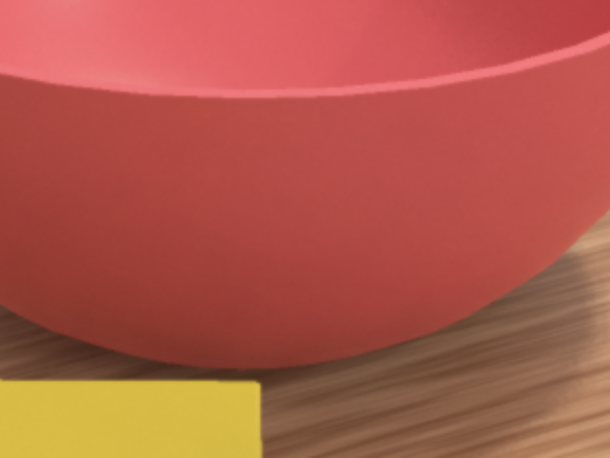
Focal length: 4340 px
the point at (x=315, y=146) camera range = 63.3 centimetres
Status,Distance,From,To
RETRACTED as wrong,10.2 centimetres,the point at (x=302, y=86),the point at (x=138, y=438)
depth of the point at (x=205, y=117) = 62.9 centimetres
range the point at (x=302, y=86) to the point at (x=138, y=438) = 19.5 centimetres
